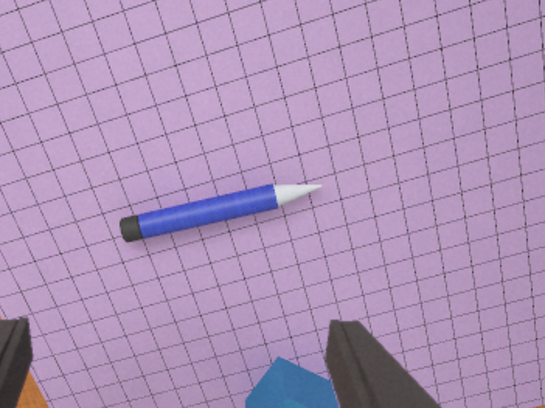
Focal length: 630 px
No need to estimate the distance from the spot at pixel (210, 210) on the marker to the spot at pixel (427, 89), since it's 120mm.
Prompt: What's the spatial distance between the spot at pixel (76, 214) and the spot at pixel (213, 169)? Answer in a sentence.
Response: I get 76mm.

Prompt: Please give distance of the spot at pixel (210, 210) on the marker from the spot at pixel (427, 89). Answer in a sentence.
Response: I'll go with the given 120mm.

